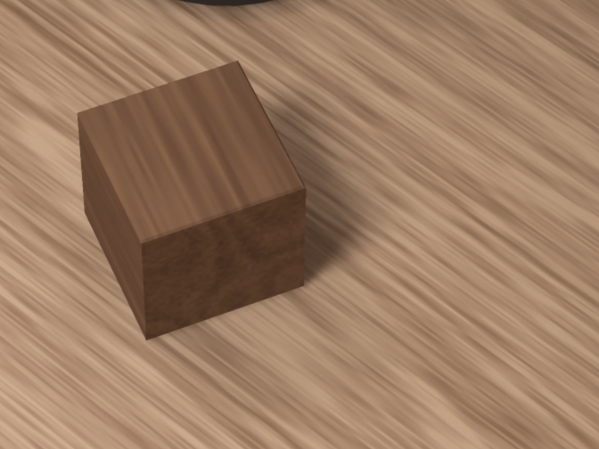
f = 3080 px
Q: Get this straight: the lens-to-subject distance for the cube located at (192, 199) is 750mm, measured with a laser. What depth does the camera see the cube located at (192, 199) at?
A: 750mm
